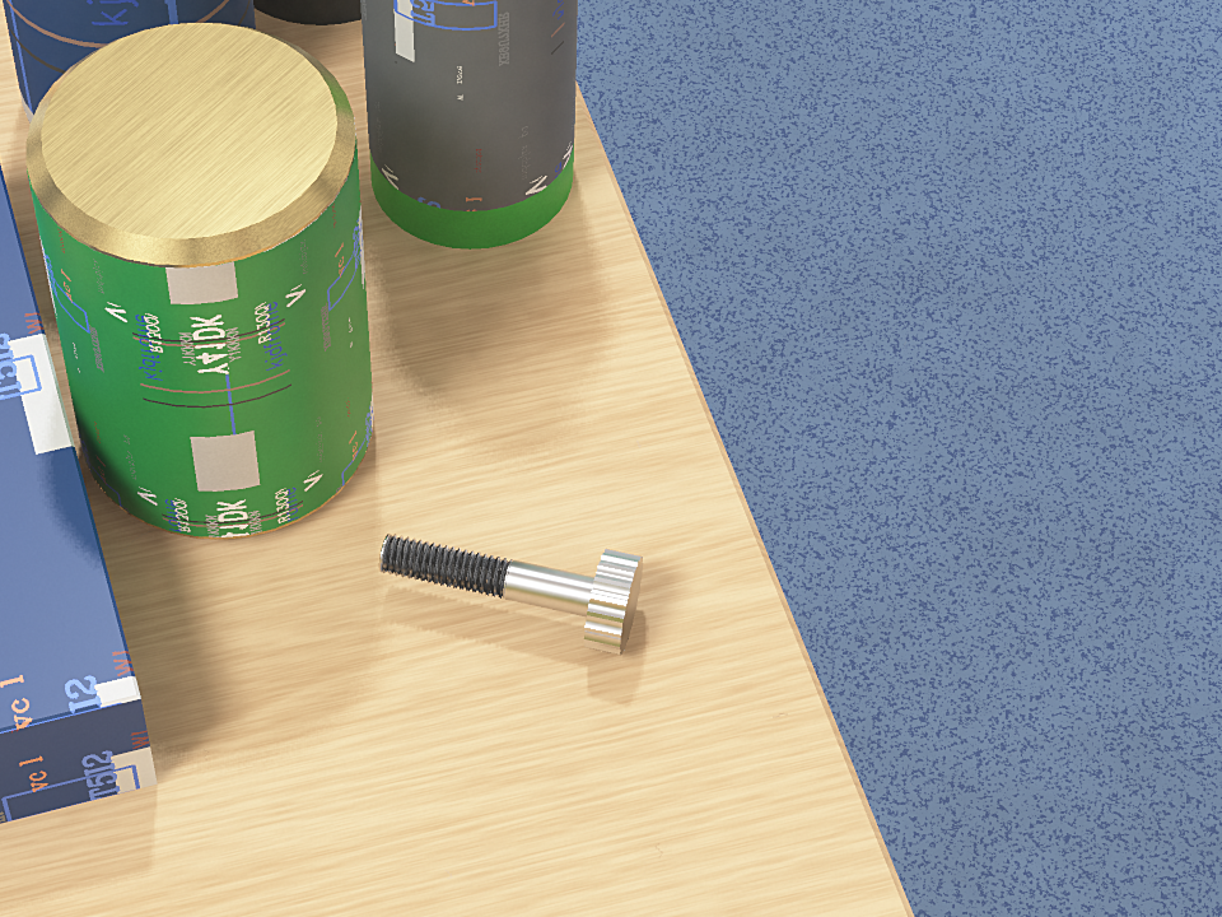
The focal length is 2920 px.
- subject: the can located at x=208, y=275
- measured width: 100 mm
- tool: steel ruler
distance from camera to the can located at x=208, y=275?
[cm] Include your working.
Physical size = 10.0 cm (as stated)
Edges: (51, 292), (364, 269)
Size in pixels = √((364 - 51)² + (292 - 269)²) = 314 px
Depth = focal length × physical size / size in pixels = 2920 × 10.0 / 314 = 93.0 cm
